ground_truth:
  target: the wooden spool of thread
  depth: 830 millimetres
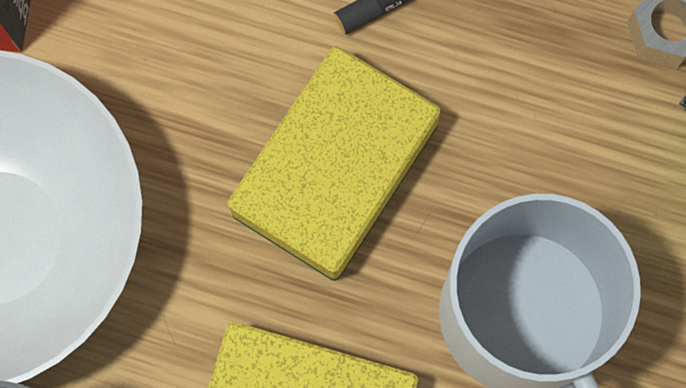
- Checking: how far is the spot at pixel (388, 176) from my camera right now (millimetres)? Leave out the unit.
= 674
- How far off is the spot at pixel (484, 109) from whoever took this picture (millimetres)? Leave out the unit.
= 714
